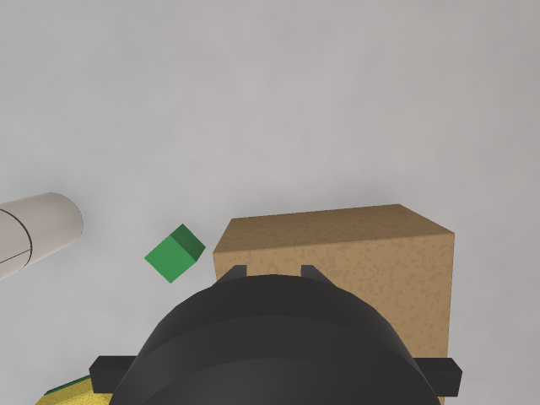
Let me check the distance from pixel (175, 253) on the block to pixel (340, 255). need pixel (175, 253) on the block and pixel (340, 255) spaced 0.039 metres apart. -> 0.138 metres
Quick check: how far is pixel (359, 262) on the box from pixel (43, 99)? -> 0.292 metres
